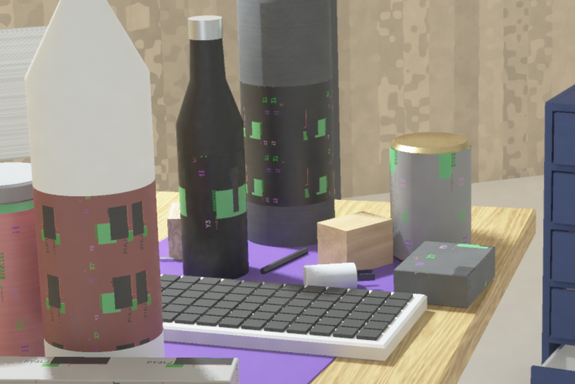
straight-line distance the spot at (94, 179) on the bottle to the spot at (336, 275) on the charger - 33.3 cm
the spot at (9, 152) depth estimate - 297.7 cm
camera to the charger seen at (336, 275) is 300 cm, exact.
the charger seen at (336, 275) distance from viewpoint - 300 cm
